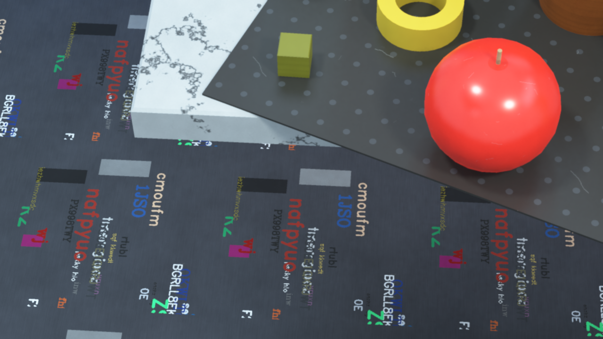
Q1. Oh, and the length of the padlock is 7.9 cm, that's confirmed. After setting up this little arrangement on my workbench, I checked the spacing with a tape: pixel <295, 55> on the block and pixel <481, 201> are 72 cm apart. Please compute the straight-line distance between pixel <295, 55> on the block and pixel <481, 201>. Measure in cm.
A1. 72cm

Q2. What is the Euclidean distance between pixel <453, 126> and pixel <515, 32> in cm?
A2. 11.8cm

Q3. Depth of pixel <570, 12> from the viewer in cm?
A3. 77cm

